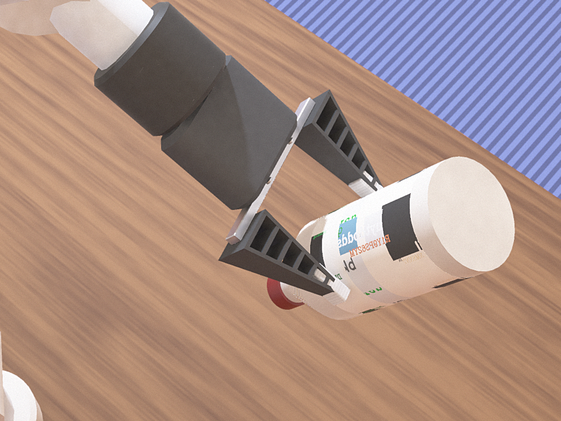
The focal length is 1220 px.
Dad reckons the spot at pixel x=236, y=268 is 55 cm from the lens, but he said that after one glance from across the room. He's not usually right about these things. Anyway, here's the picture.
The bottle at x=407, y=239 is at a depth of 70 cm.
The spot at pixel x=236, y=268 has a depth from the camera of 102 cm.
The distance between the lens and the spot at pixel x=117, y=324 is 99 cm.
